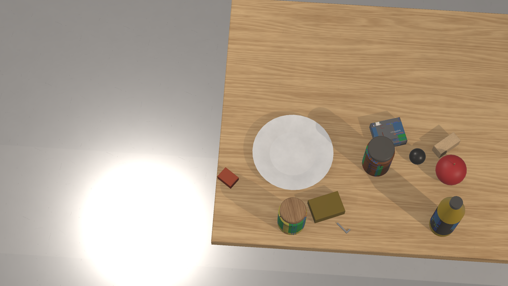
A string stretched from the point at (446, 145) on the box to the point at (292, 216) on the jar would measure 0.47 metres.
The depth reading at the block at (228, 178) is 2.38 metres.
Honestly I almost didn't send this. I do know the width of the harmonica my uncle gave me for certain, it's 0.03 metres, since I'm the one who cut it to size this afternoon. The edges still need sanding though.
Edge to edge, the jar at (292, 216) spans 0.07 metres.
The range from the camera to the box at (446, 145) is 2.4 metres.
